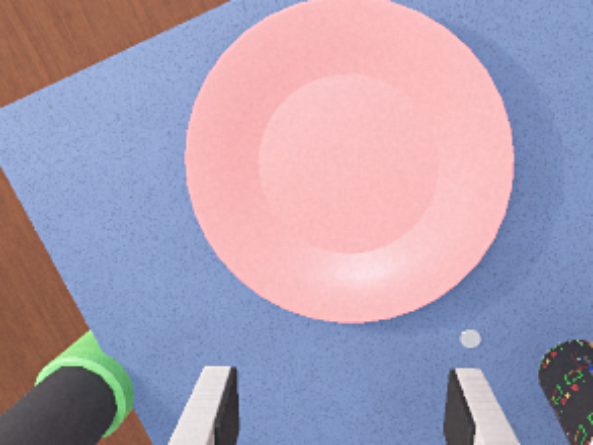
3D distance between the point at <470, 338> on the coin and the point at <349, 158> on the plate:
0.2 metres.
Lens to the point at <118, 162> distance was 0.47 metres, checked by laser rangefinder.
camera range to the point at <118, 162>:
0.47 metres.
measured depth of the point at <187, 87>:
0.44 metres.
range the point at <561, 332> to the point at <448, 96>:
0.23 metres.
